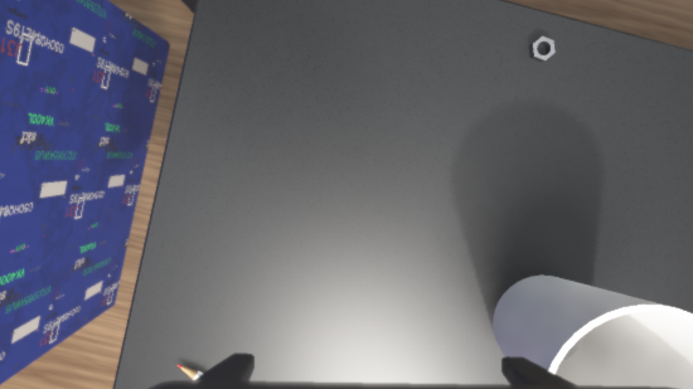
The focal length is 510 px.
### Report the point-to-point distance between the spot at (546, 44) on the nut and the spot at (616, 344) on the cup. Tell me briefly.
It's about 18.7 centimetres.

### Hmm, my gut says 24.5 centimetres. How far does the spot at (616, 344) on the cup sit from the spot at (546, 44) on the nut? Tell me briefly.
approx 18.7 centimetres

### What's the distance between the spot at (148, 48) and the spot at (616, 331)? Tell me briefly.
82.5 centimetres

